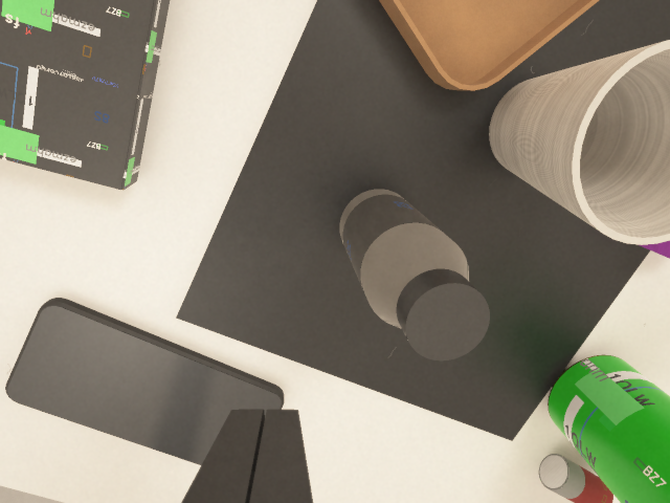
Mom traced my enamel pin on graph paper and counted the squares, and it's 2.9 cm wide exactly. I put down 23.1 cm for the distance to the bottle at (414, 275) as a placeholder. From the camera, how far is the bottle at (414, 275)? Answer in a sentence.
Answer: The bottle at (414, 275) sits about 16.7 cm away.
